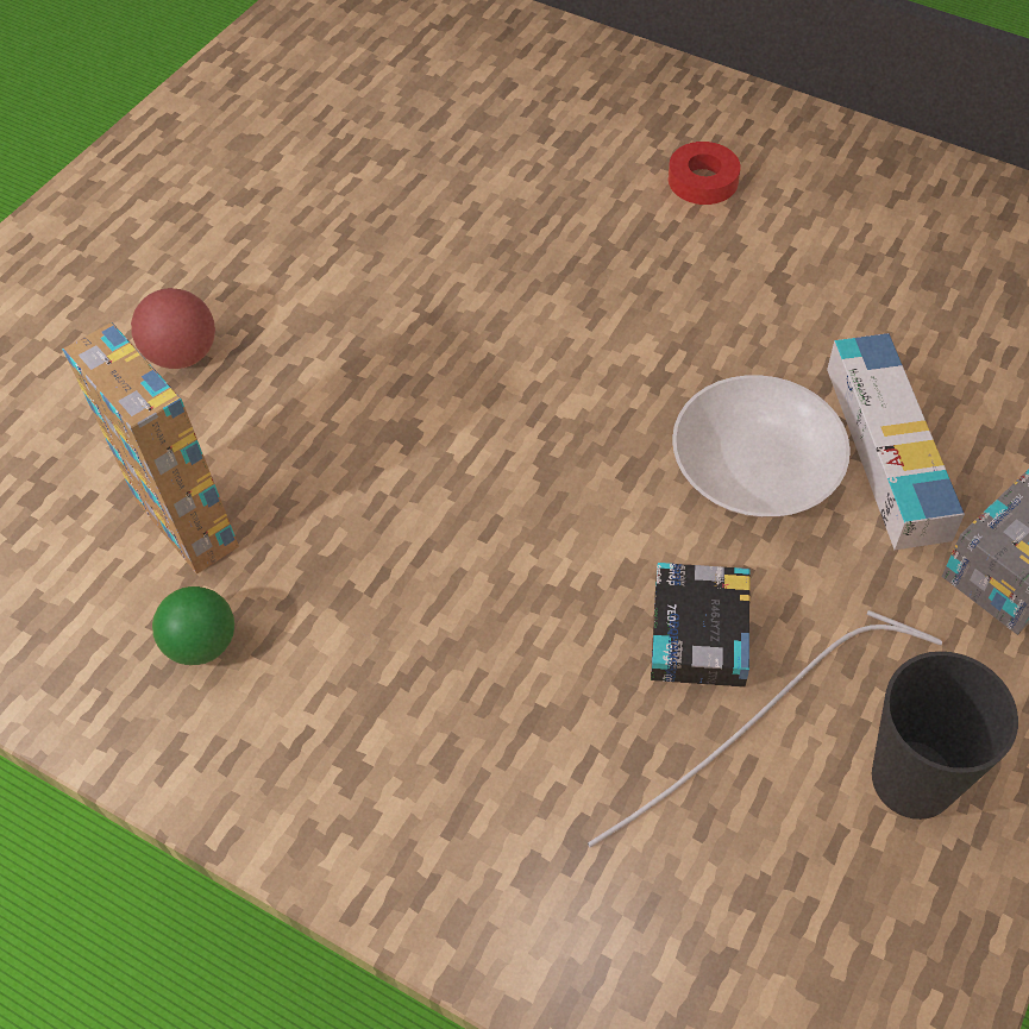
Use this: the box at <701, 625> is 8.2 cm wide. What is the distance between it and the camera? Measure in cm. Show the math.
Real span = 8.2 cm (your figure)
Edge pixels: (653, 622), (748, 627)
Apparent span = sqrt((748 - 653)^2 + (627 - 622)^2) = 95 px
Focal length: about 1300 px
Distance from the camera = focal length * real span / apparent span = 1300 * 8.2 / 95 = 112.2 cm
